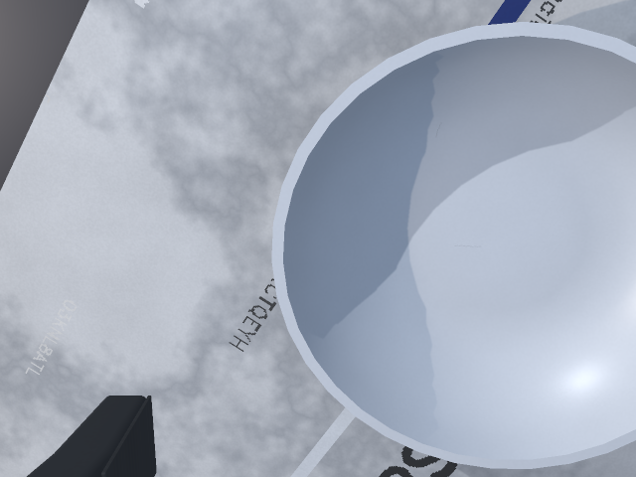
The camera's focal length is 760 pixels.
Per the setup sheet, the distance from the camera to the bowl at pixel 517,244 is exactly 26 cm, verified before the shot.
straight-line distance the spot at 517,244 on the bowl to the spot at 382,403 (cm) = 7.2
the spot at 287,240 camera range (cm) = 24.1
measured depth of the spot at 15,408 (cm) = 32.9
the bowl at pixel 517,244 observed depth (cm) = 26
